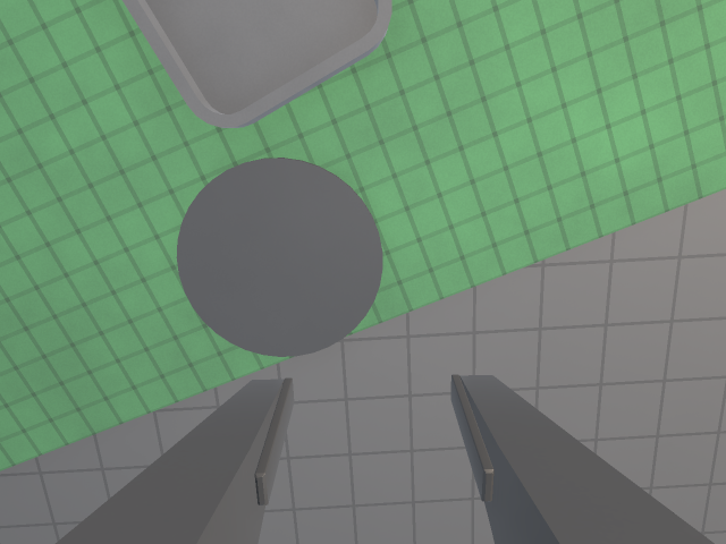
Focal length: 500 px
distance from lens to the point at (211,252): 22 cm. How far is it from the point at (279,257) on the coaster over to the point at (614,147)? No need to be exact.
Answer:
15 cm.
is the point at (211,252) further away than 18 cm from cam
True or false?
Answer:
True.
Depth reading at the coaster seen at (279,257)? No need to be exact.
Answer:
22 cm.
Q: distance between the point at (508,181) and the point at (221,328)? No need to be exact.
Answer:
15 cm.
